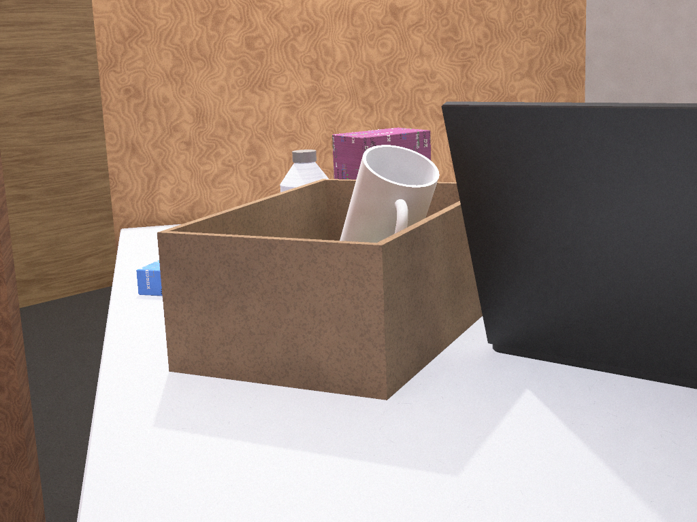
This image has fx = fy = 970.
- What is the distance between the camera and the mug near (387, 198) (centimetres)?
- 86.9 centimeters
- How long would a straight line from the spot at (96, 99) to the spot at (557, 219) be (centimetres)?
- 428.2 centimeters
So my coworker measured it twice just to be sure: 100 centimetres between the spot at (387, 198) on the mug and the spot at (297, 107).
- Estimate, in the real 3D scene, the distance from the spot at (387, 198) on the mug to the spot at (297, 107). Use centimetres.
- 100 centimeters
